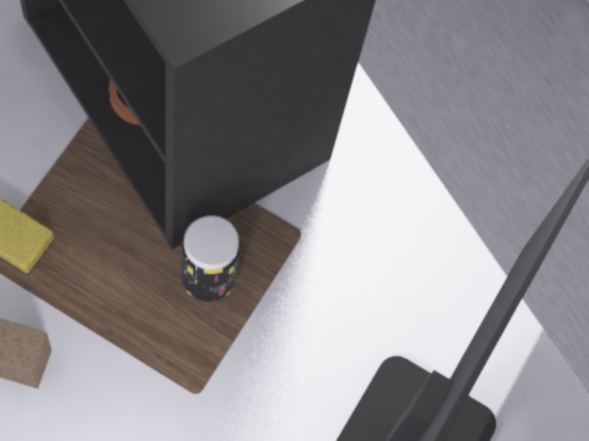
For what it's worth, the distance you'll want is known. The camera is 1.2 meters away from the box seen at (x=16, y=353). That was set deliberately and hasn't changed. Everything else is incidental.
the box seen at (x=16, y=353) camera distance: 1.2 meters
